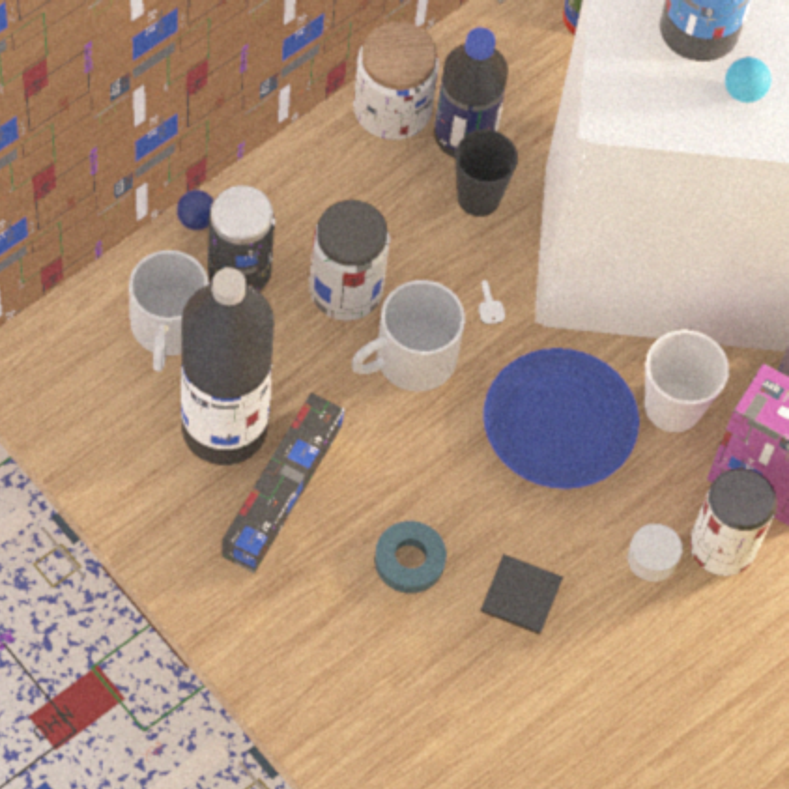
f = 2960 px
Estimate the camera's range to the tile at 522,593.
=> Approximately 2.91m.
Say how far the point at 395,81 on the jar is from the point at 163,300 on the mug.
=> Approximately 0.33m.
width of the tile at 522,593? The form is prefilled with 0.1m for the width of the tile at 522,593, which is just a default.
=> Approximately 0.06m.
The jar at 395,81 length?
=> Approximately 0.12m.
